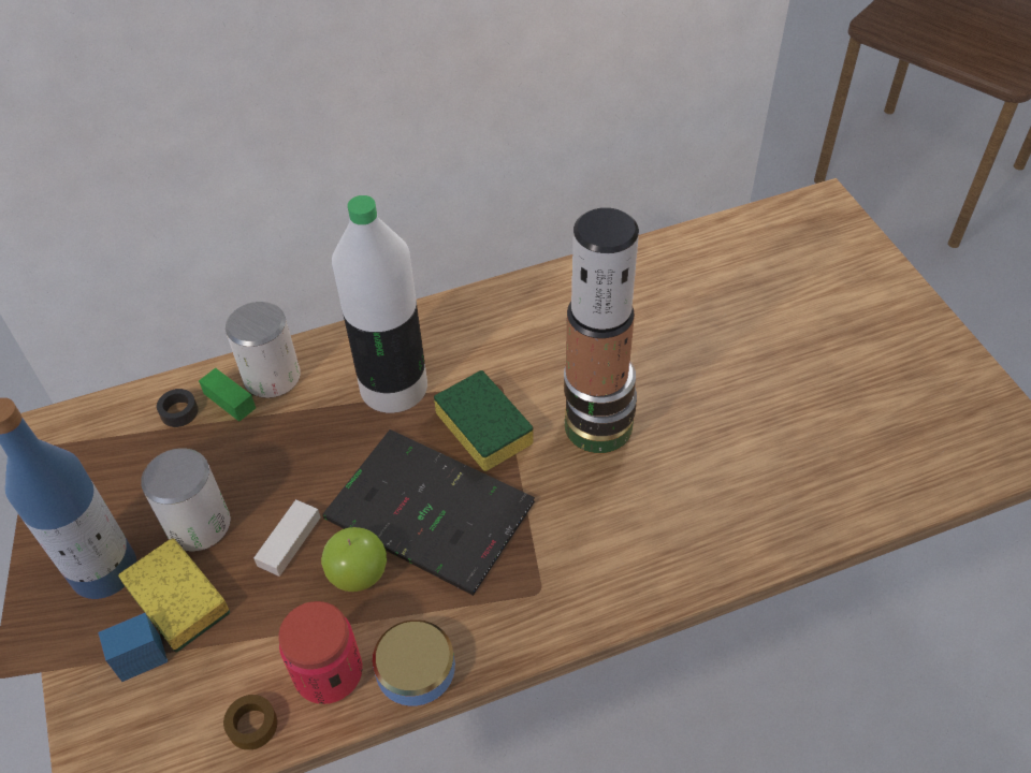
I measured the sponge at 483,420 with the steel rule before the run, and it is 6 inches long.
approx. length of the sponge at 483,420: 6 inches
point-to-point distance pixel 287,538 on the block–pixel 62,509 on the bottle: 13 inches
